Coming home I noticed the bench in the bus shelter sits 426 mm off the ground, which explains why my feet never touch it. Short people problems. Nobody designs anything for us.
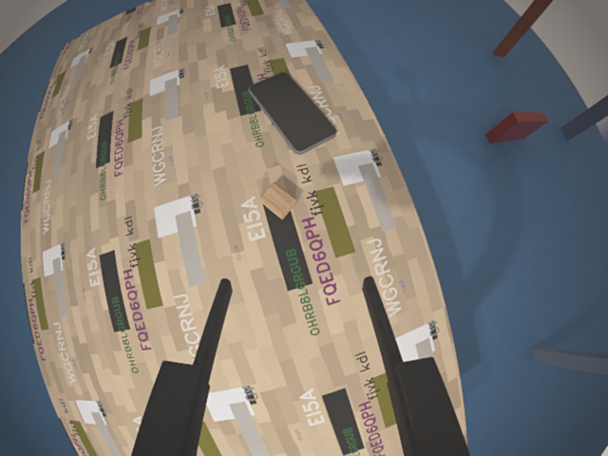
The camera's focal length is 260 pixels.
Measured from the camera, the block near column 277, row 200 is 297 mm away.
